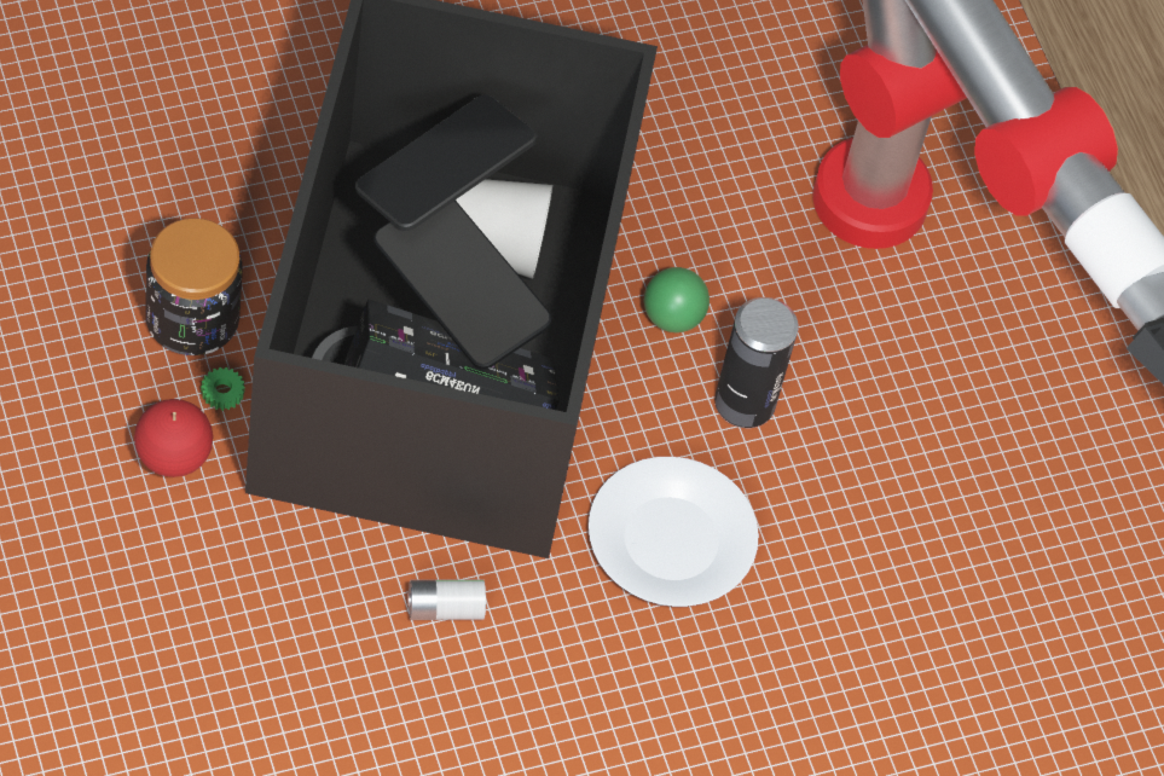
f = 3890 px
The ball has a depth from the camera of 3.3 m.
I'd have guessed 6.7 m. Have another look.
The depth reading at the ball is 3.3 m.
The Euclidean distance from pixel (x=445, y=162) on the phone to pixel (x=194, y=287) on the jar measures 0.2 m.
